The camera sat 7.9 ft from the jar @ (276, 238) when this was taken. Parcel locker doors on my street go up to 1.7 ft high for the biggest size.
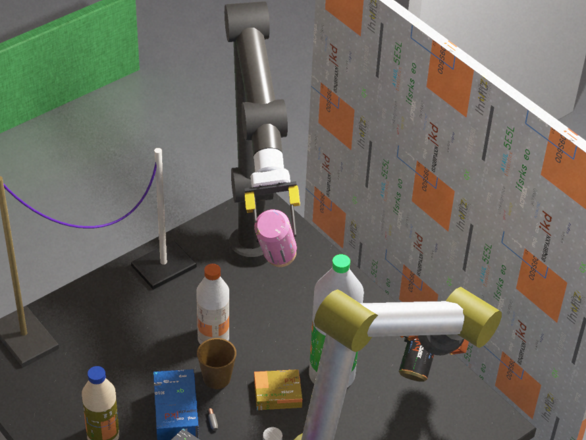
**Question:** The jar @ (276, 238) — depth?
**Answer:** 7.9 ft

